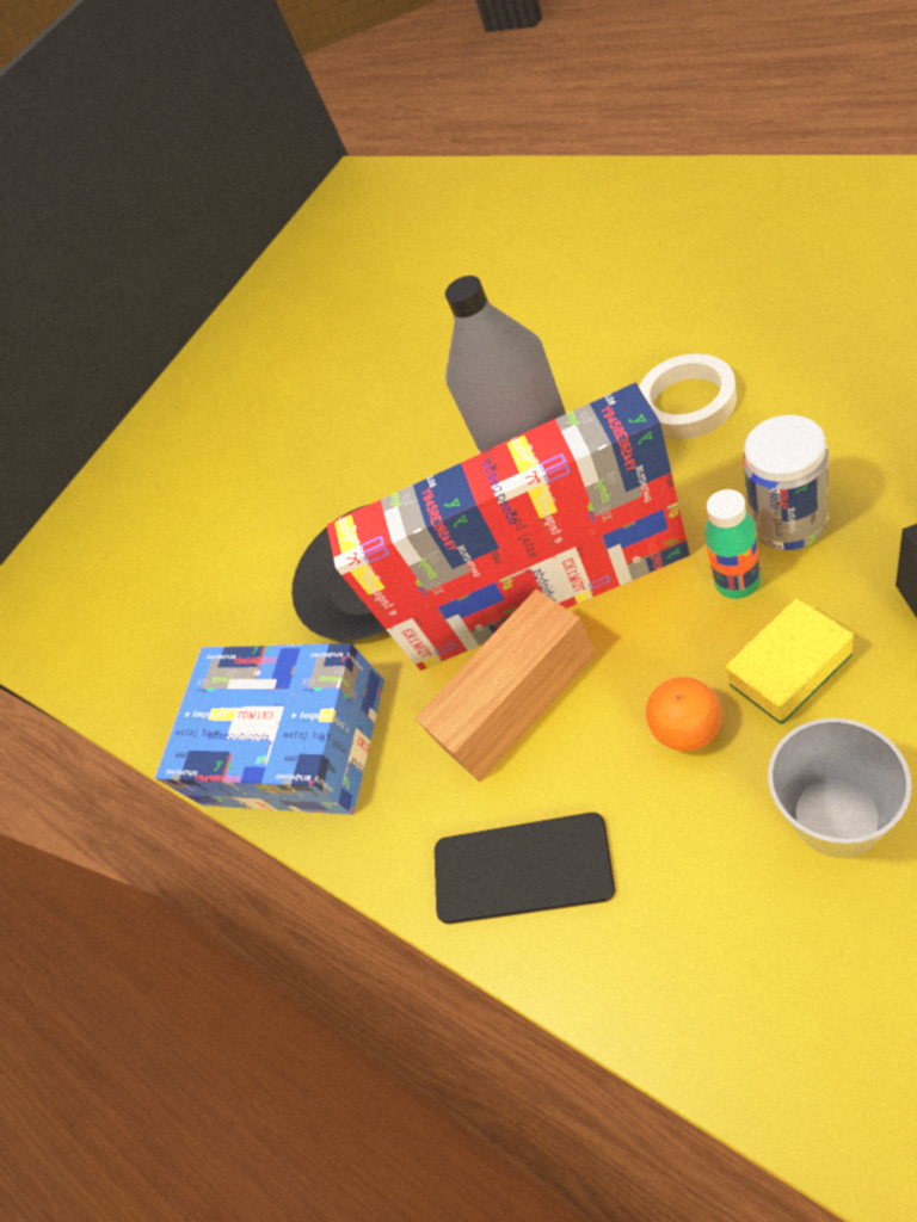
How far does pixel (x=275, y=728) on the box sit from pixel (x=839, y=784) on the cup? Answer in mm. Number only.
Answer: 490
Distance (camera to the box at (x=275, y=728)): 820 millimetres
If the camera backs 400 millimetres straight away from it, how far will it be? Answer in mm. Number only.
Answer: 1220
